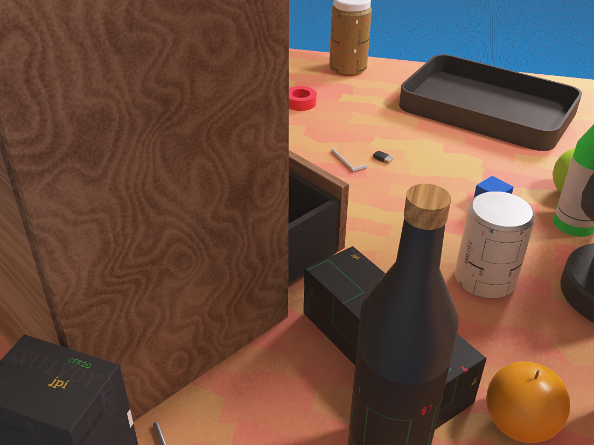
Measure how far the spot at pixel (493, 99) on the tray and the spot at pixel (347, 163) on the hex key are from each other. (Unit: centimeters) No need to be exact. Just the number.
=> 34
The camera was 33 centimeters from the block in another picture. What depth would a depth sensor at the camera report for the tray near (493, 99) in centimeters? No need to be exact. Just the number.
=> 120
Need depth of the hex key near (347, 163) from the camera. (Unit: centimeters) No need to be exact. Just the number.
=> 103
